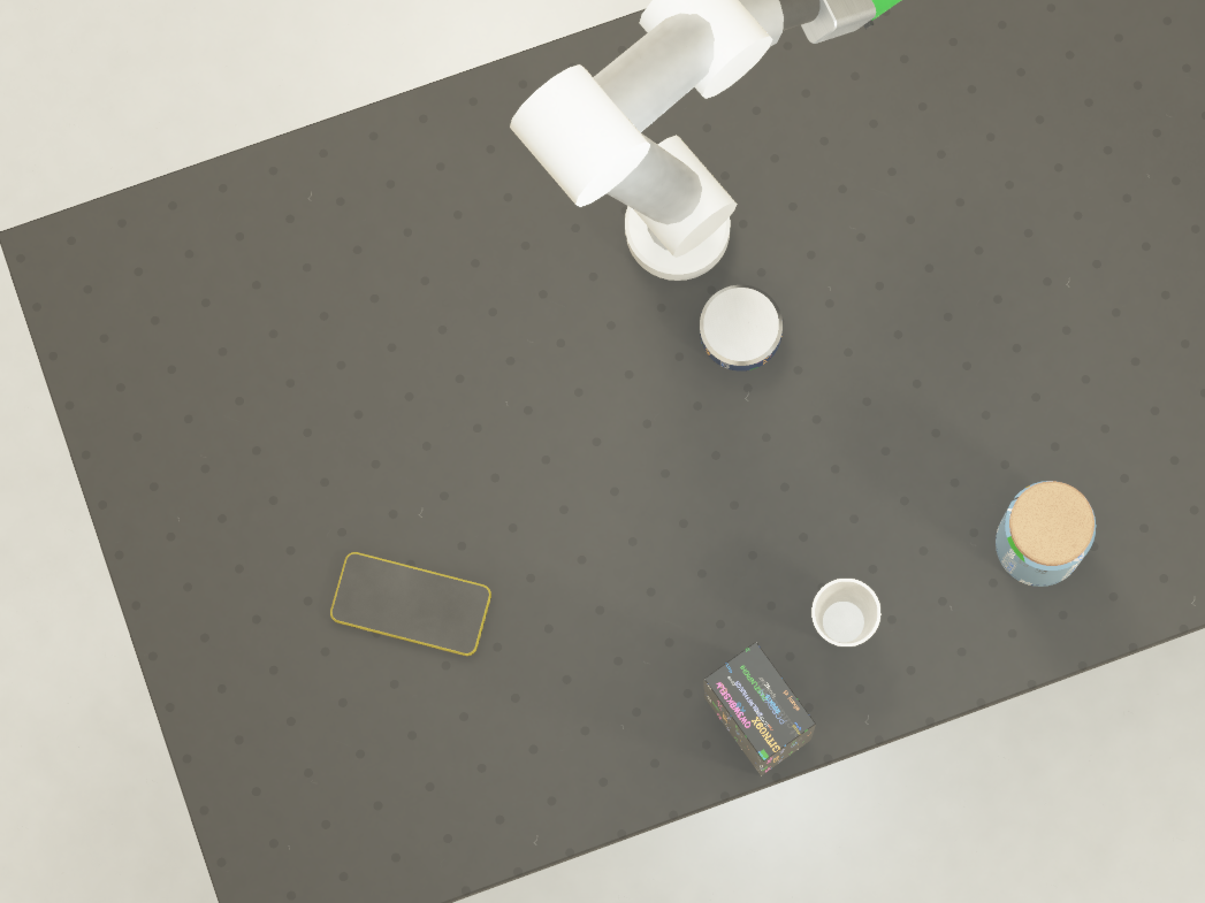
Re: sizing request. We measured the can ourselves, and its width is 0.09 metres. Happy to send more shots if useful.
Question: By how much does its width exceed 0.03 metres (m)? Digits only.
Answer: 0.06

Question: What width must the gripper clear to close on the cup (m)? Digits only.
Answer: 0.07

